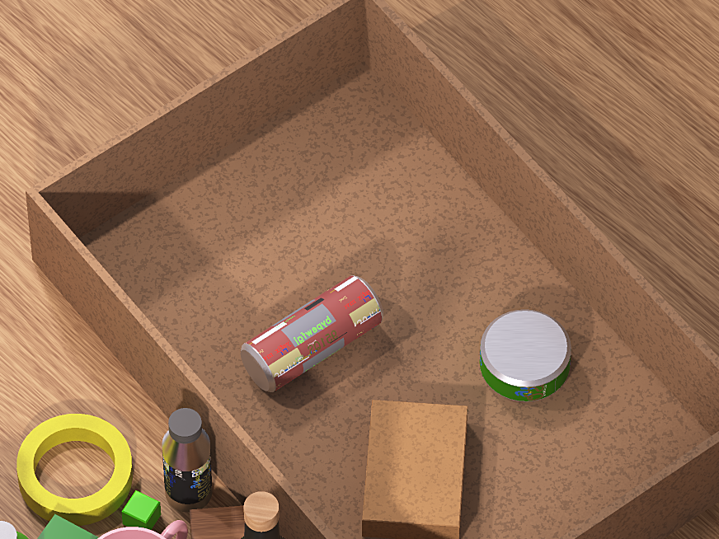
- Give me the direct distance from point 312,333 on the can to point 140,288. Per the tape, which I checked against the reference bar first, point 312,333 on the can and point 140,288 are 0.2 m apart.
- 0.2 m
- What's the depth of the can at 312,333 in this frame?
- 4.7 m
